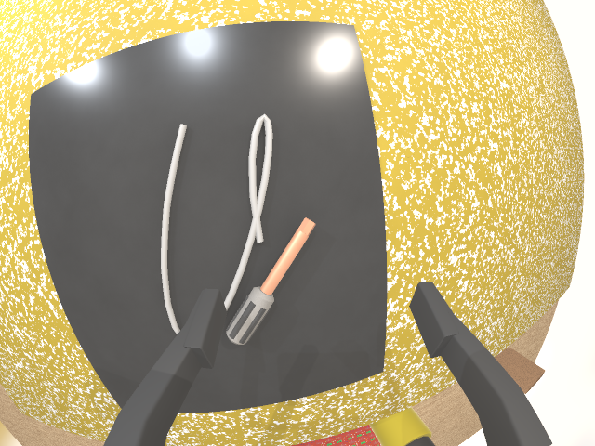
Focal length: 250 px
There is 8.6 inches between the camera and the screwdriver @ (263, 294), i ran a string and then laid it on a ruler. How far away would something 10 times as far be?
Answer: It works out to 86 inches.
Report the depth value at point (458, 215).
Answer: That's 11.2 inches.
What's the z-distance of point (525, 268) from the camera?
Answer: The depth is 14.2 inches.
